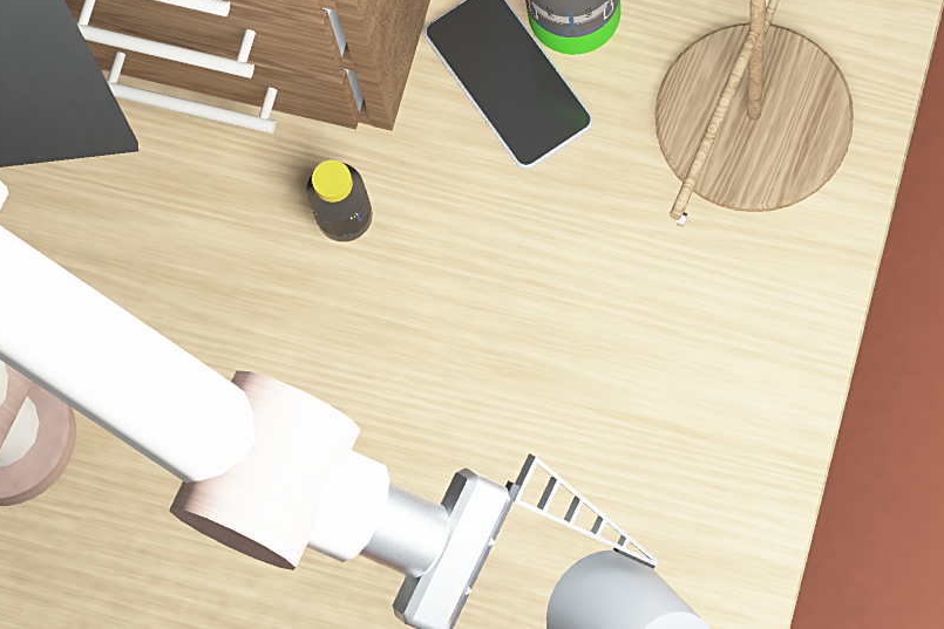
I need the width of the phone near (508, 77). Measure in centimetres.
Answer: Somewhere near 7 cm.
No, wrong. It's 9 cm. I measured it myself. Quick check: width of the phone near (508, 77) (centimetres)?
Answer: No need to estimate: it's 9 cm.
